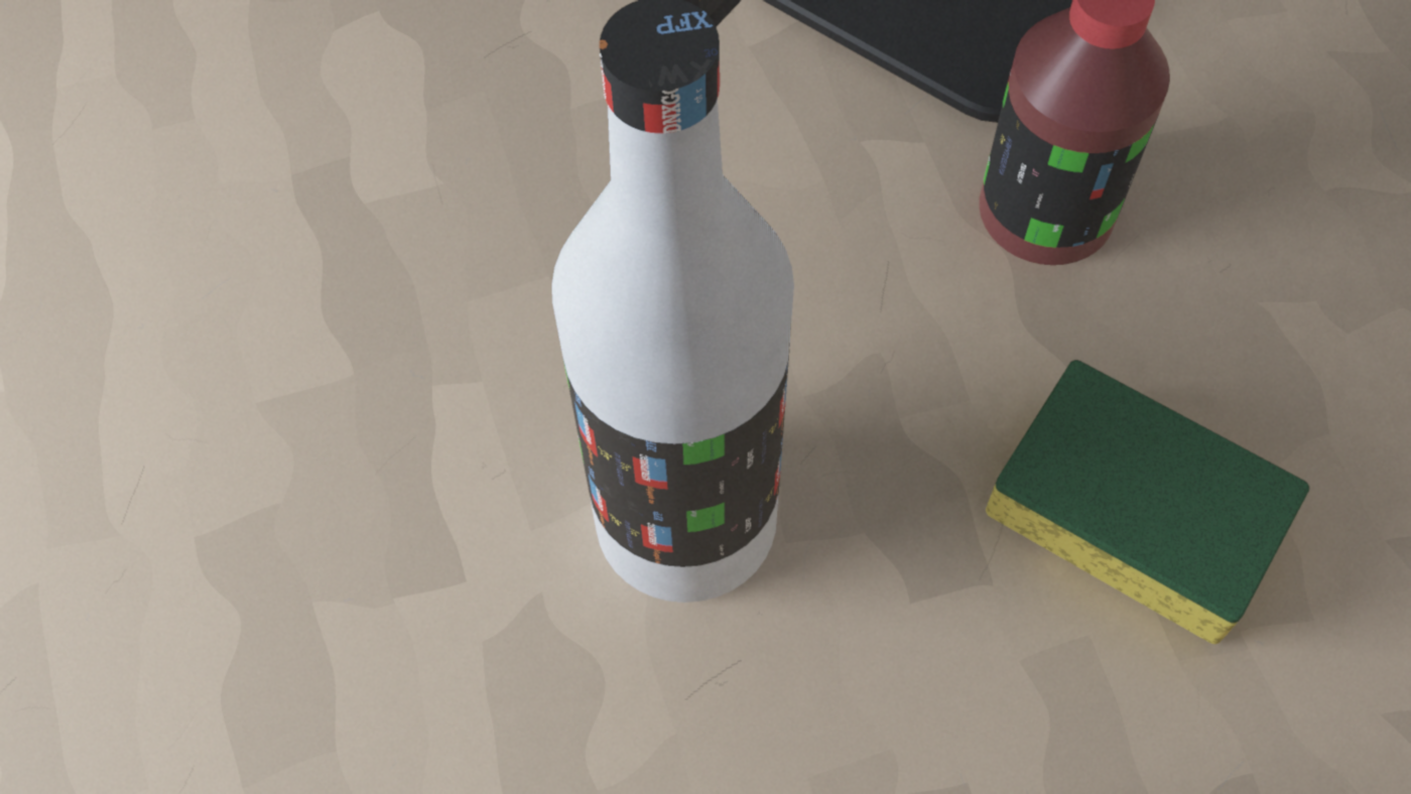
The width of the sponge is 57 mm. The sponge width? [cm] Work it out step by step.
Actual span: about 5.7 cm, as given
There's nothing to calculate: the width is 5.7 cm.
